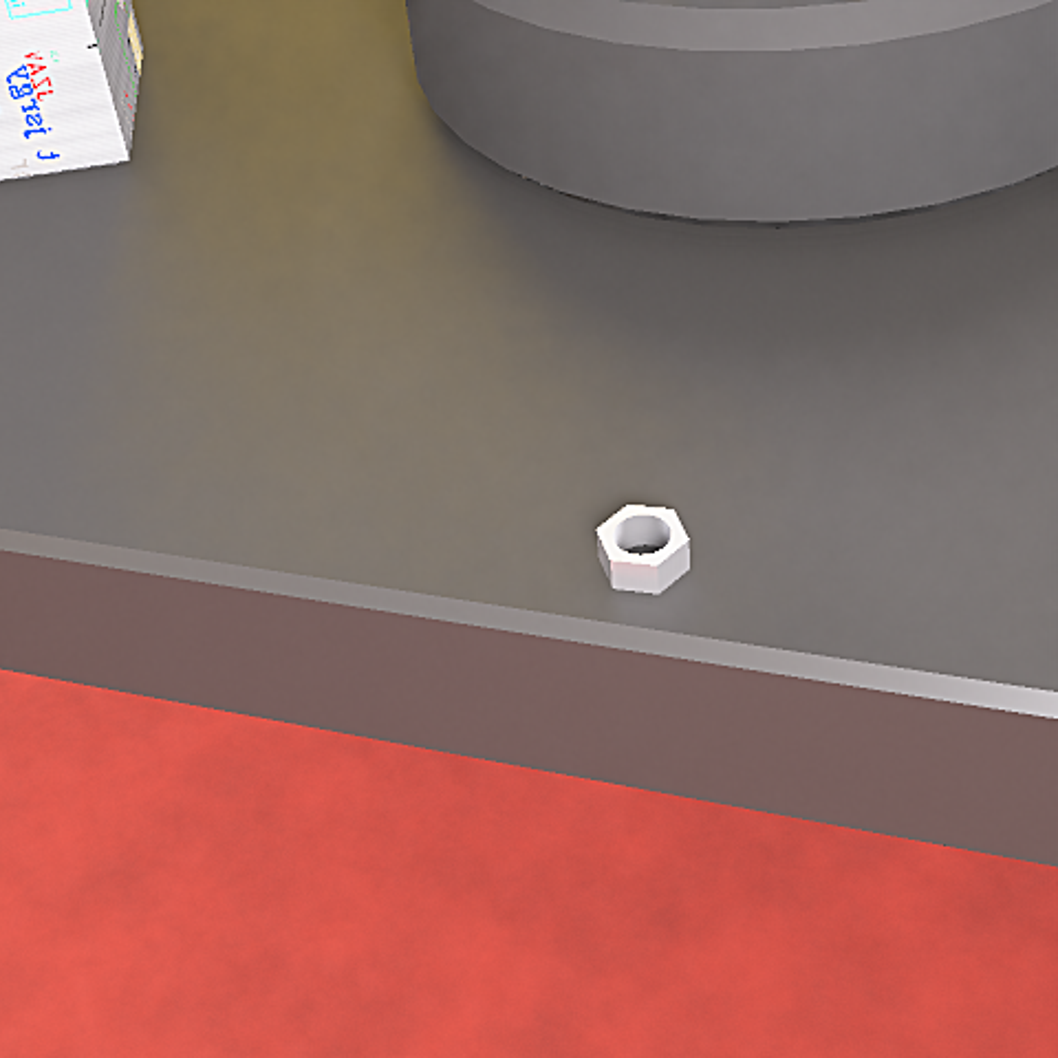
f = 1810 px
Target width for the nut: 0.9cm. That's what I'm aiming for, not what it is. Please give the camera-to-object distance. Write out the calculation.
True size ≈ 1.1 cm
Opposite edges: (598, 549), (688, 549)
Size in the image = 688 - 598 = 90 px
Distance from the camera = focal length · true size / size in the image = 1810 · 1.1 / 90 = 22.1 cm
